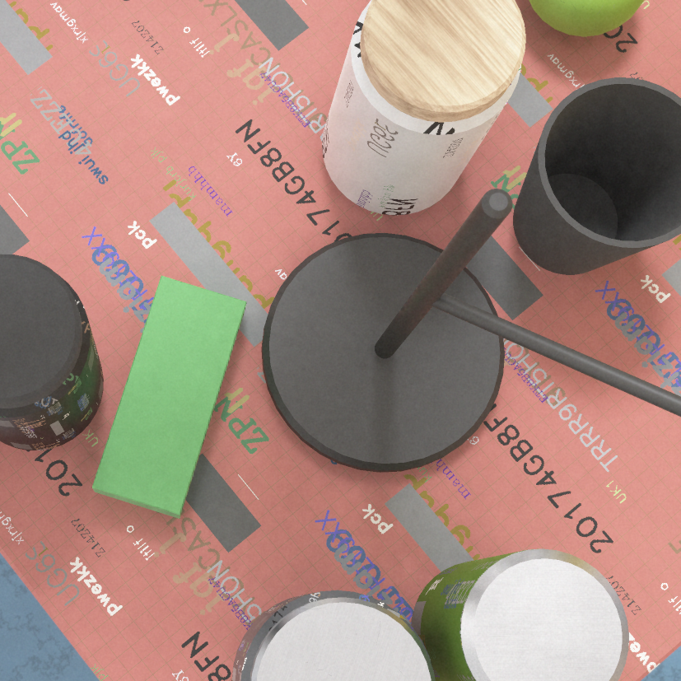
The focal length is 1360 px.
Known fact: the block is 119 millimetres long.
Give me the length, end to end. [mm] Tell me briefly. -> It's 119 millimetres long.
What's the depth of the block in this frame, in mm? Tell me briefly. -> 708 millimetres.
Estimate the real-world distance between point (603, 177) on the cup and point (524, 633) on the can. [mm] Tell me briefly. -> I get 287 millimetres.
